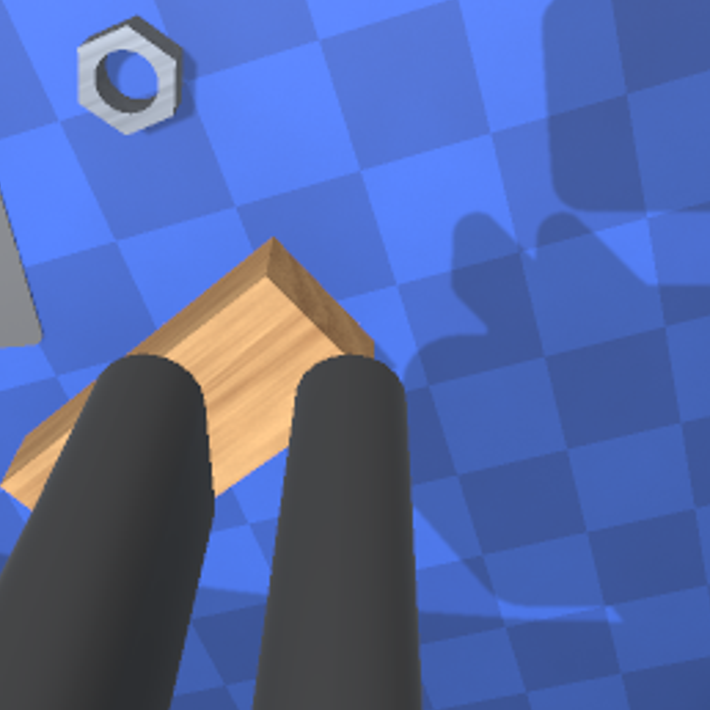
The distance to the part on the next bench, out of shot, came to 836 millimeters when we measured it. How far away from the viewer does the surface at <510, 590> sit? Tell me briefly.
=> Somewhere near 279 millimeters.
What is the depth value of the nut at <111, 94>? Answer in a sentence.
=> I'd estimate 202 millimeters.
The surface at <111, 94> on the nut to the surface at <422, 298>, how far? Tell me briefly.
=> Just about 83 millimeters.
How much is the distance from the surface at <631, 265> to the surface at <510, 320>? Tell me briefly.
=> Approximately 31 millimeters.
